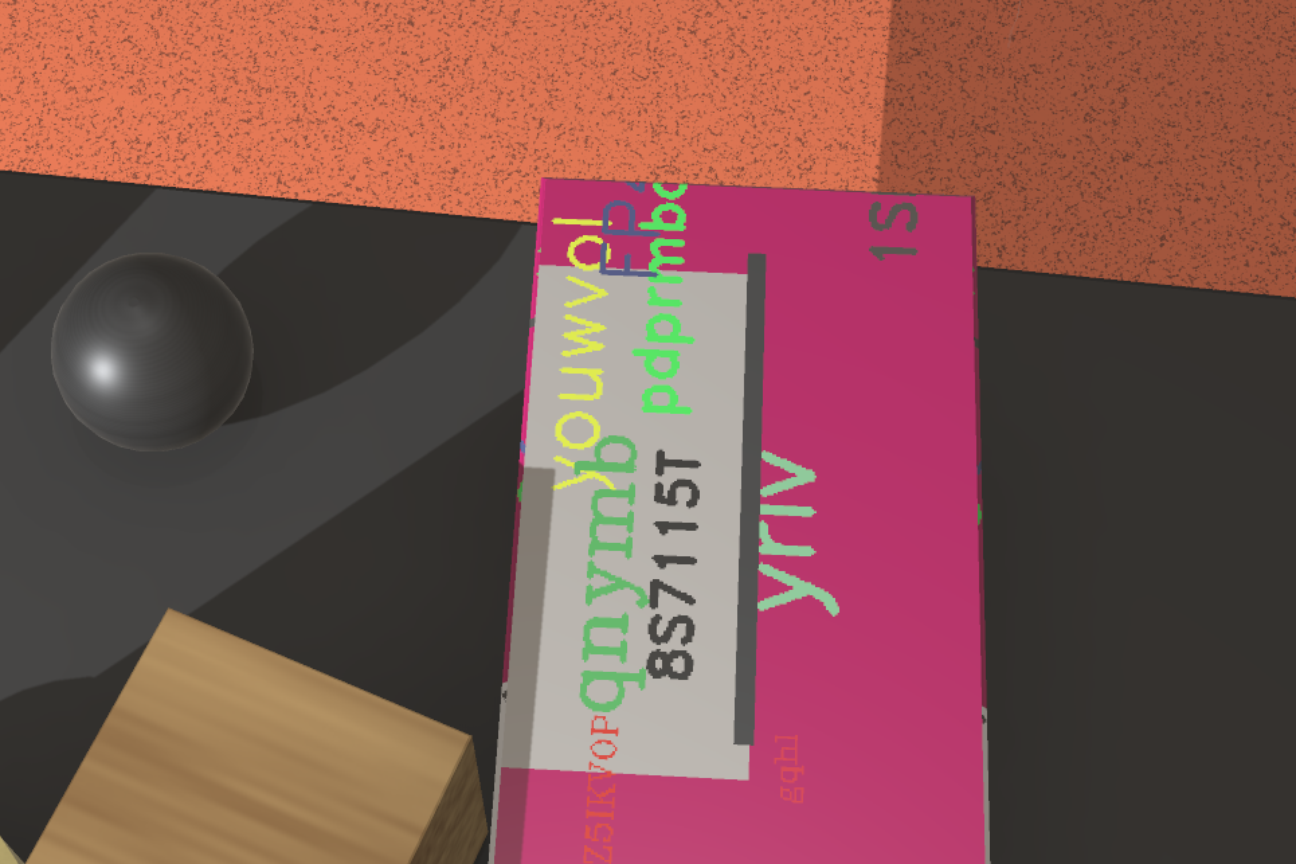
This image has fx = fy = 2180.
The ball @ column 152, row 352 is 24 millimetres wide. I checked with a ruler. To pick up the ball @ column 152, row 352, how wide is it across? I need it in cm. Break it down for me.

Real size = 2.4 cm (your figure)
Answer: 2.4 cm
